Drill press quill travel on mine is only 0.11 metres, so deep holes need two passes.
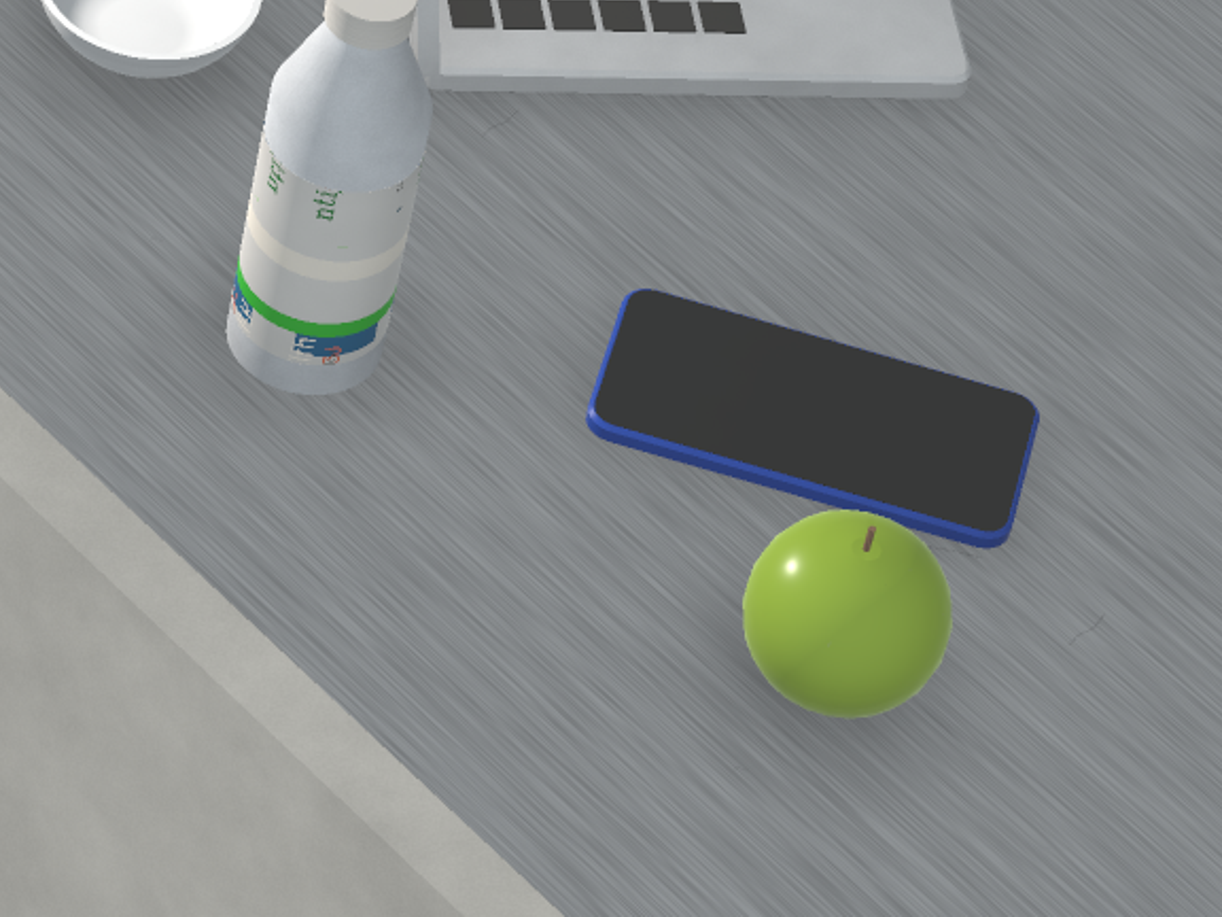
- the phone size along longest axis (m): 0.15
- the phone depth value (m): 2.36
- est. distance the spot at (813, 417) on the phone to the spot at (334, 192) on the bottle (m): 0.2
